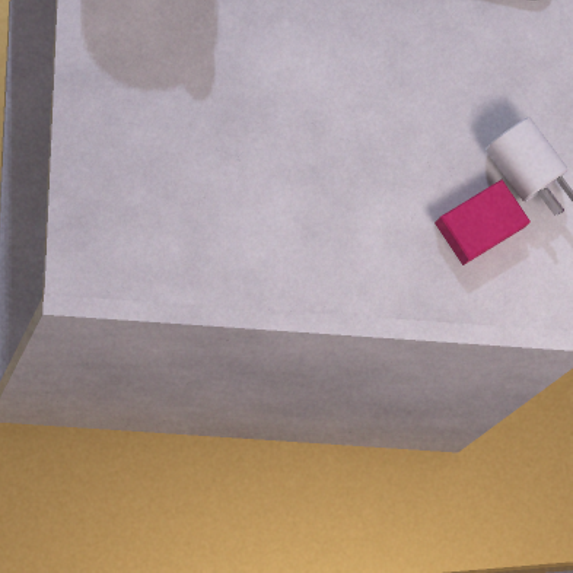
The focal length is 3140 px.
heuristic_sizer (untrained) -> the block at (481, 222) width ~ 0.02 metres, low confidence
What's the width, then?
0.03 metres

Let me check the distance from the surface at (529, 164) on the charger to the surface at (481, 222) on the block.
0.04 metres

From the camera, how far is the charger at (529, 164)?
1.66 metres

